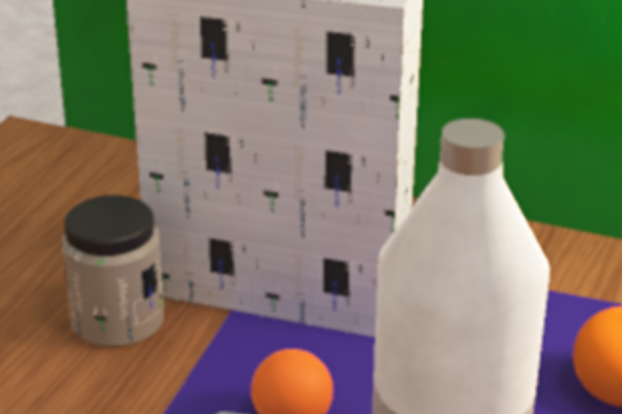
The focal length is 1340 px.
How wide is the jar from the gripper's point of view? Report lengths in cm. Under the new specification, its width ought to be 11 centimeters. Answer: About 7.2 cm
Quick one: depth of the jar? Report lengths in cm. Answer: About 99.9 cm
